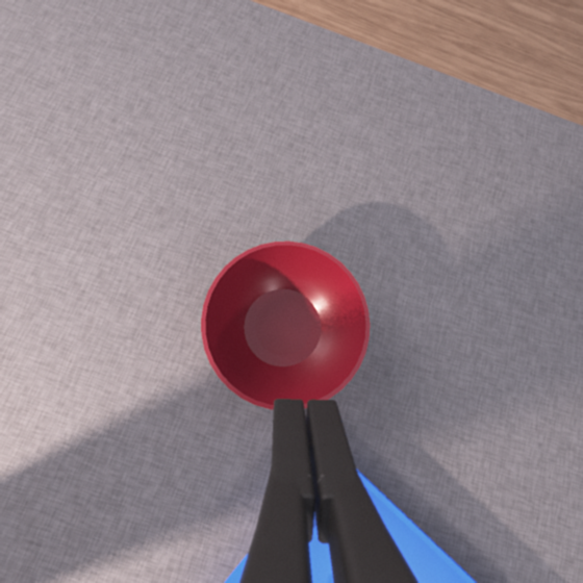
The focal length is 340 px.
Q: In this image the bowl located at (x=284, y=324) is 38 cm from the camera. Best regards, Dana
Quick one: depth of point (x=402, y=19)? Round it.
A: ~186 cm.
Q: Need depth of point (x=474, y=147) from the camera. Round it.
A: ~46 cm.
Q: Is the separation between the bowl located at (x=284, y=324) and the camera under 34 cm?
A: No.
